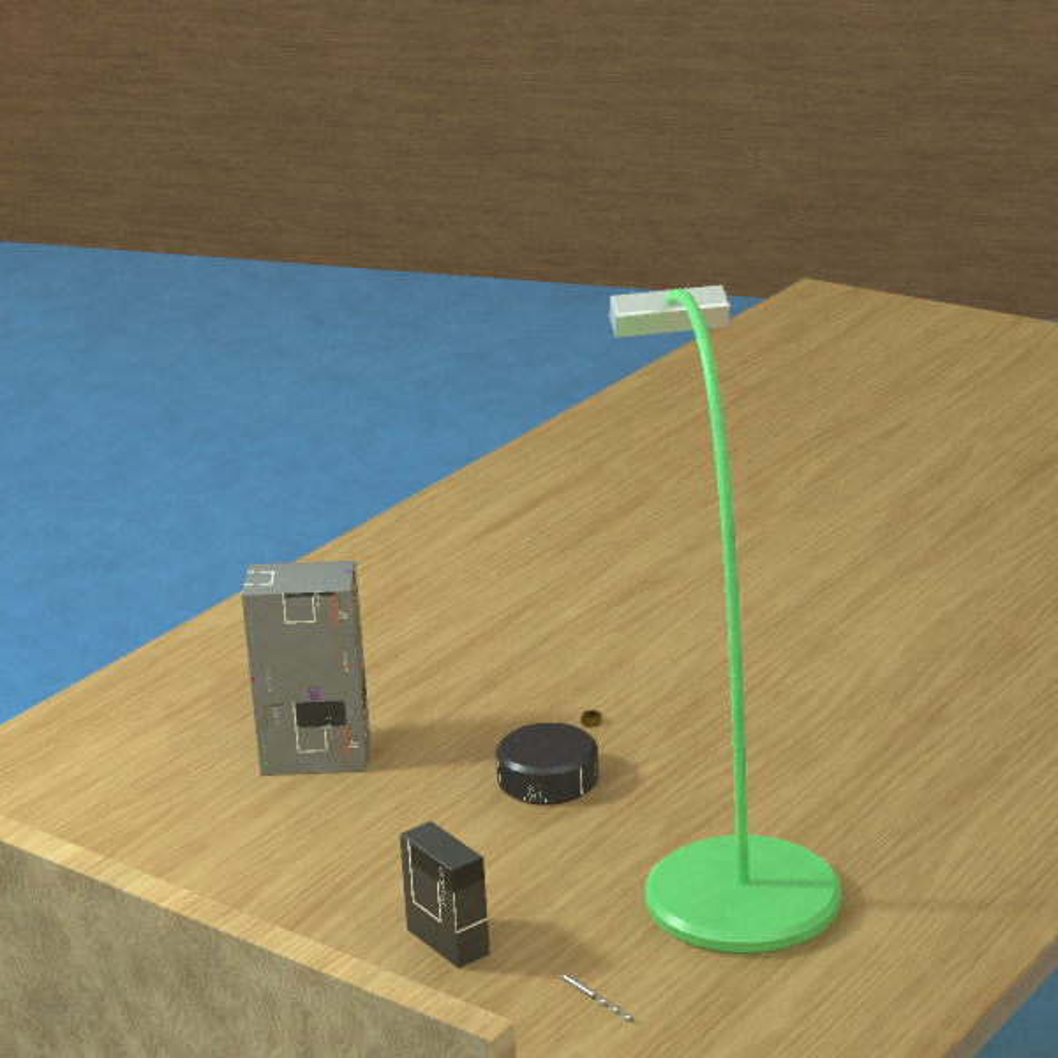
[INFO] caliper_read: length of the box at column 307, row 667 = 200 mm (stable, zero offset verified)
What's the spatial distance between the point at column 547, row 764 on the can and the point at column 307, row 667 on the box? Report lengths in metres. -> 0.24
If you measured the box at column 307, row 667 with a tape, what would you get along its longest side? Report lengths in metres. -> 0.2
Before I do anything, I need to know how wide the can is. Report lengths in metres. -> 0.09
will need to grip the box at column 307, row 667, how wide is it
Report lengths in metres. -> 0.1
